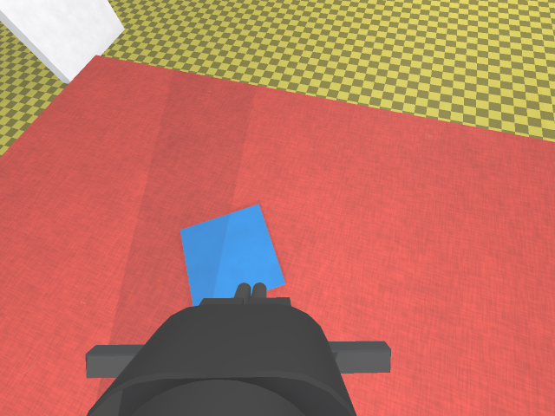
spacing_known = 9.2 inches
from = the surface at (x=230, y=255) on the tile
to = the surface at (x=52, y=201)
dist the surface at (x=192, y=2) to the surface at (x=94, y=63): 57.1 inches.
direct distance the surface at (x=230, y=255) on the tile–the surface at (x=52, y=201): 9.2 inches.
